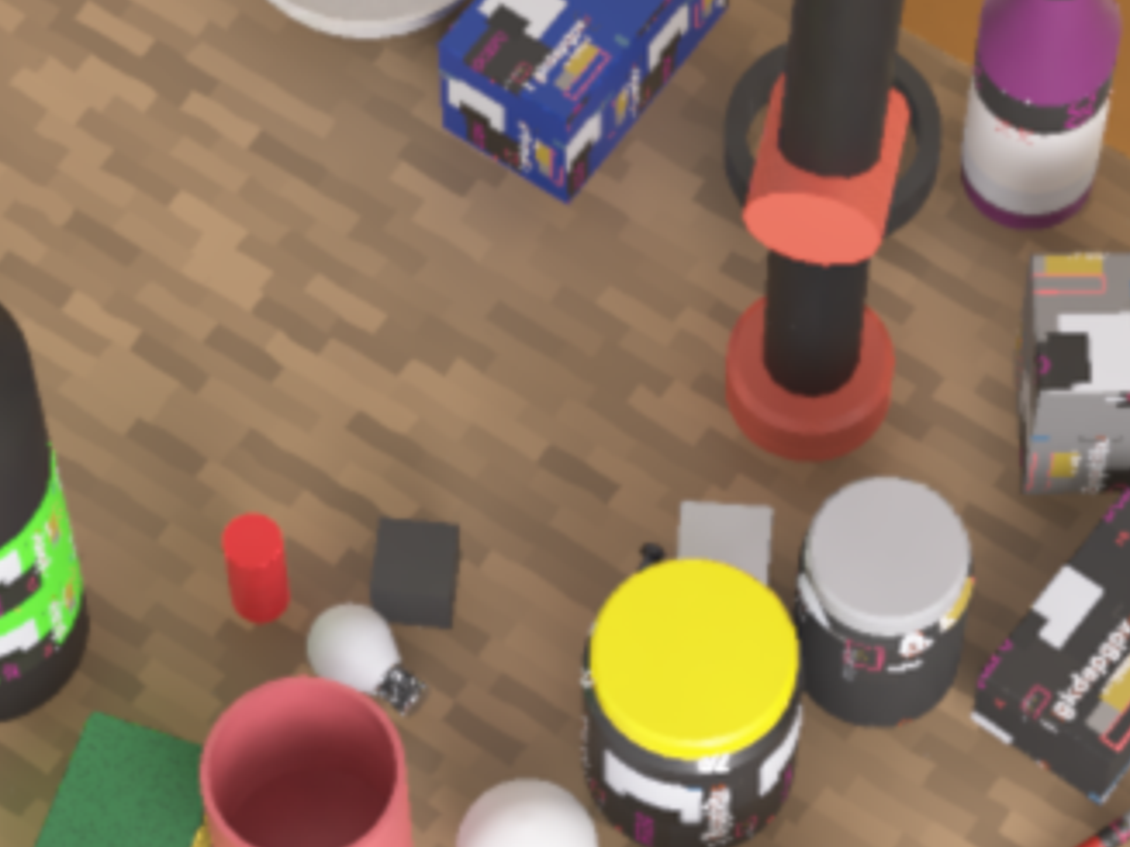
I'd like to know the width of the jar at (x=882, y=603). 7 cm
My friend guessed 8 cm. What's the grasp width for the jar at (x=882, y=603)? 7 cm
